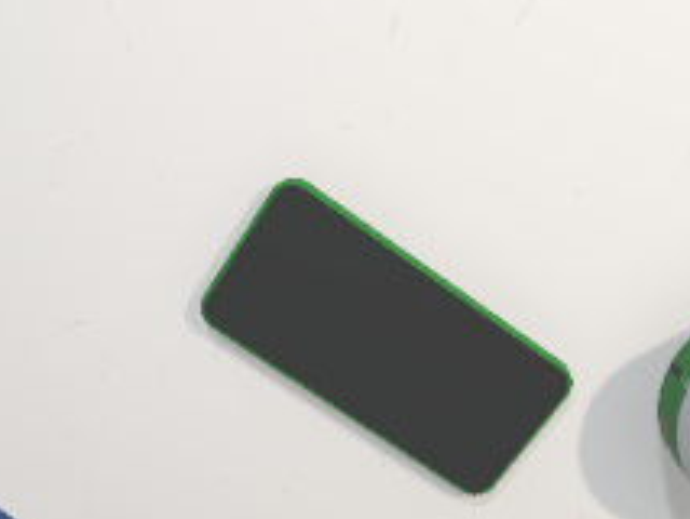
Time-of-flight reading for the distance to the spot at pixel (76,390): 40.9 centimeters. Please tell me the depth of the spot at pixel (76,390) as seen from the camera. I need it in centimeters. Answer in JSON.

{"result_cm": 40.9}

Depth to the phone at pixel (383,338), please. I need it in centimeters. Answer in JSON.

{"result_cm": 38.3}

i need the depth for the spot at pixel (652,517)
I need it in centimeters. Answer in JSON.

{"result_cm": 39.8}

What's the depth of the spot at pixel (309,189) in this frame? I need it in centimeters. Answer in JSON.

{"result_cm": 37.4}

